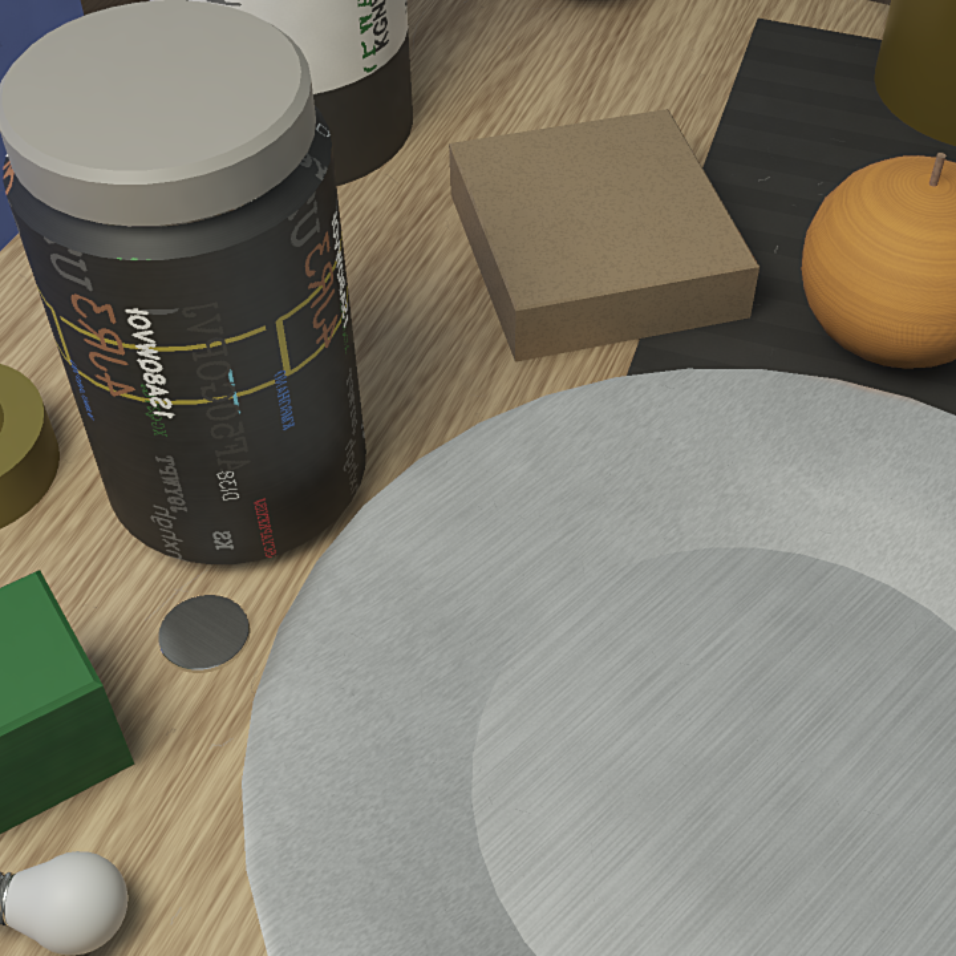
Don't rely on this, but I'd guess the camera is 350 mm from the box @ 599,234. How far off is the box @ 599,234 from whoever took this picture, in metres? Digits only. 0.452
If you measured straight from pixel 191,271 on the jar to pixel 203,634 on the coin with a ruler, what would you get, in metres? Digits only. 0.112
